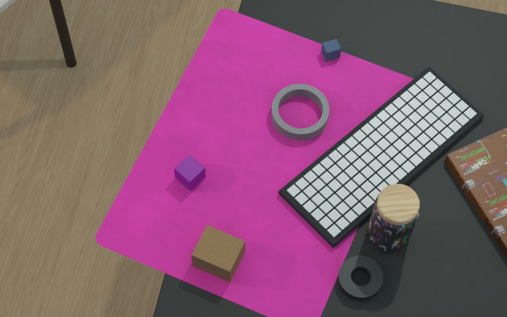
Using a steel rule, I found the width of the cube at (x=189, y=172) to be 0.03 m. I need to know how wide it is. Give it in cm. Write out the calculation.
Actual span = 3.0 cm, as given
Answer: 3.0 cm
